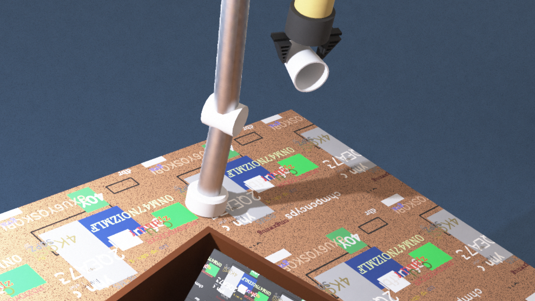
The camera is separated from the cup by 1.89 meters.
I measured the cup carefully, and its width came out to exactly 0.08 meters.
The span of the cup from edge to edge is 0.08 meters.
